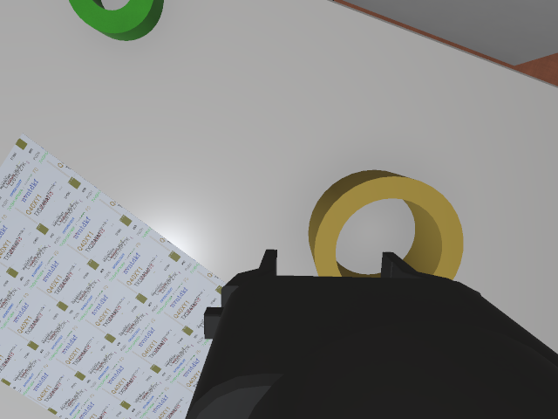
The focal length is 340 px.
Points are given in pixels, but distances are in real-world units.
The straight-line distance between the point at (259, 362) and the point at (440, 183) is 260mm.
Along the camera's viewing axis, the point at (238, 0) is 251mm out.
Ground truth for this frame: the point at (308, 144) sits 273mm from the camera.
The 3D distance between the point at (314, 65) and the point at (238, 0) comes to 73mm.
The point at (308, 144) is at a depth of 273mm.
